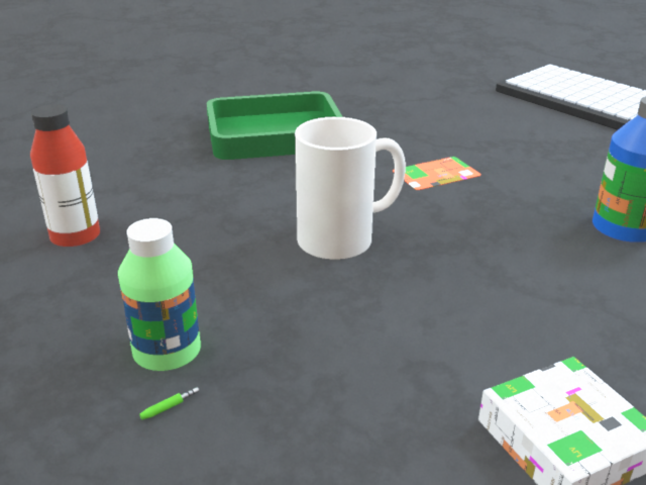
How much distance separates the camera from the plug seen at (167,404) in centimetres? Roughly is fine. 49
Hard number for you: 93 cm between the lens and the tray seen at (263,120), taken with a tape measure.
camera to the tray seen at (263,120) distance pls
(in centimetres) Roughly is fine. 93
